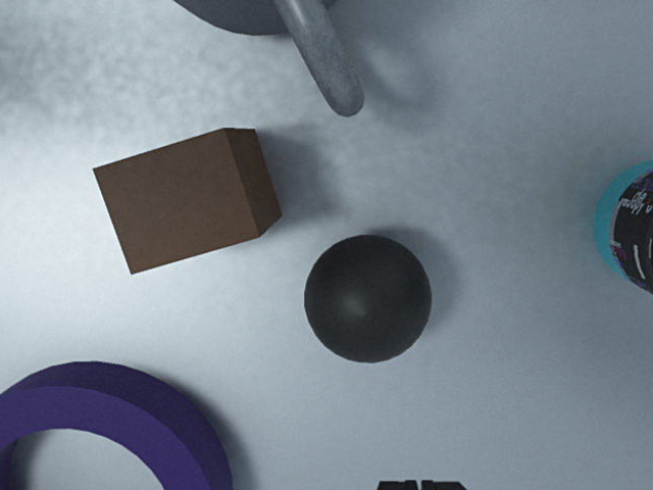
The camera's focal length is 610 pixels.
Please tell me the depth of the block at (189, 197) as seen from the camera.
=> 176 mm
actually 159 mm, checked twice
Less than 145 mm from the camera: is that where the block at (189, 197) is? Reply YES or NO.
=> NO
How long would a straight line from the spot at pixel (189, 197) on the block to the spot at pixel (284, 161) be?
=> 48 mm
